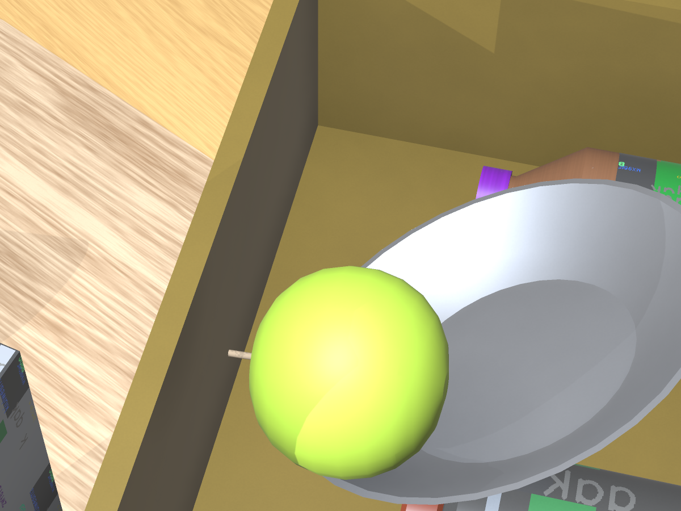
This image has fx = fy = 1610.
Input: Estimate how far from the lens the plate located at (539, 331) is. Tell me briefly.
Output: The plate located at (539, 331) is at a depth of 62.3 cm.
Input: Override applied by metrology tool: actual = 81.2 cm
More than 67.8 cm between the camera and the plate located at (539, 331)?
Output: yes
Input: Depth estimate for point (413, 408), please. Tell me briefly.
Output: Seen from the camera, point (413, 408) lies at a depth of 70.8 cm.
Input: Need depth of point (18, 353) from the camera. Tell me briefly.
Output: Seen from the camera, point (18, 353) lies at a depth of 63.1 cm.
